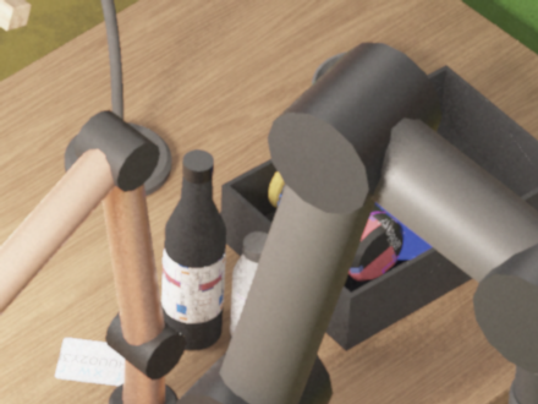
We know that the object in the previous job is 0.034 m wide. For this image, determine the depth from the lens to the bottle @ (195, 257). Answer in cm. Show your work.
Real size ≈ 6.0 cm
Edges: (163, 249), (226, 251)
Size in the image = √((226 - 163)² + (251 - 249)²) = 63 px
Focal length ≈ 3970 px
Distance from the camera = focal length · real size / size in the image = 3970 · 6.0 / 63 = 378.1 cm
